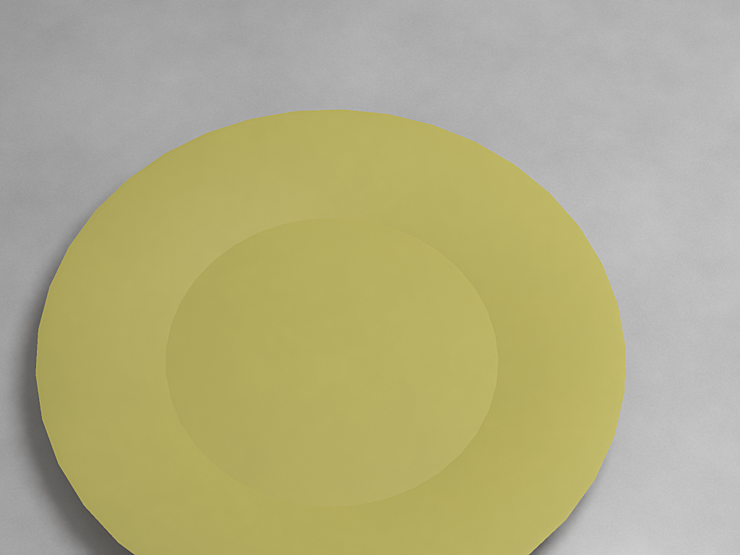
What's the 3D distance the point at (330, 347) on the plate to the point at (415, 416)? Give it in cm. Roughly 4.8 cm.
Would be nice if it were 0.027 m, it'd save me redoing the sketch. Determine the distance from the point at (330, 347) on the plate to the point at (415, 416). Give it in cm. Roughly 4.8 cm.
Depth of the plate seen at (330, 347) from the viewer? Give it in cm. Roughly 64.7 cm.
